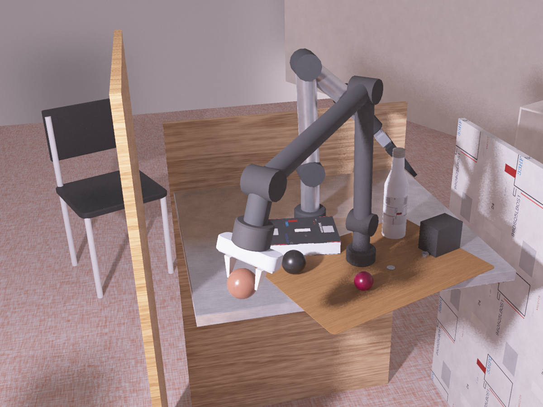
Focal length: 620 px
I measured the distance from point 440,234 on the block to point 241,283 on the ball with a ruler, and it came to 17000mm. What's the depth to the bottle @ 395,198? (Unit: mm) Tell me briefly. It's about 1533mm away.
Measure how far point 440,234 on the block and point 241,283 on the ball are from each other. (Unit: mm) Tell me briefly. About 611mm, going by the photo. Is 17000mm a typo?
